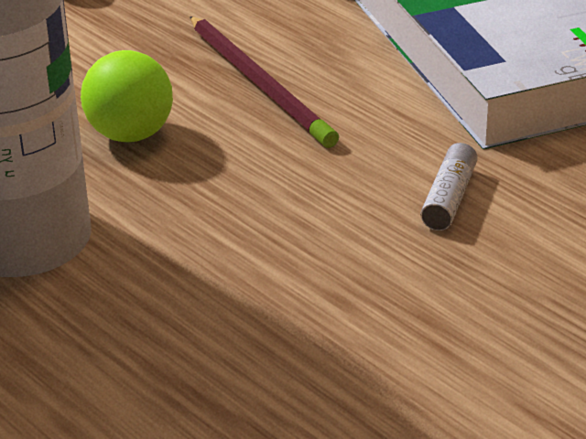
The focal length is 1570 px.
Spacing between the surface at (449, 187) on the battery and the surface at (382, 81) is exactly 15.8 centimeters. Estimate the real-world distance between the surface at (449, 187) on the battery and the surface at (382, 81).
15.8 centimeters.
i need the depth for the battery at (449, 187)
94.1 centimeters.
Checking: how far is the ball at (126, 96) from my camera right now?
98.3 centimeters.
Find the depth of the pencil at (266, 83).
105.7 centimeters.
